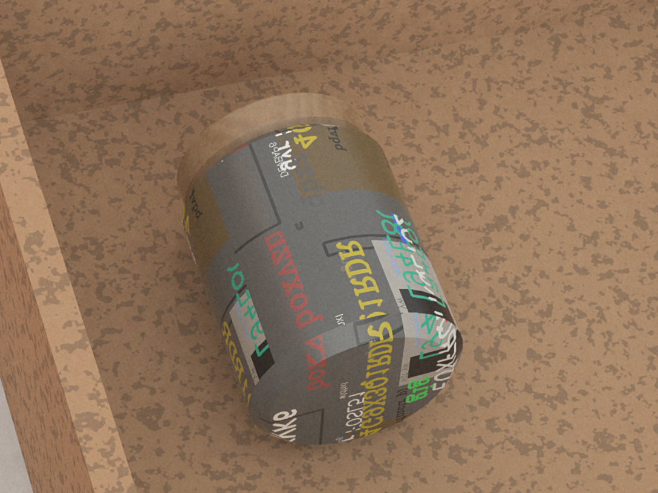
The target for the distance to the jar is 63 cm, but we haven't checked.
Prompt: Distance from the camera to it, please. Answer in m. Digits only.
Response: 0.751

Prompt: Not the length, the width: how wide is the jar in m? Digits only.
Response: 0.078

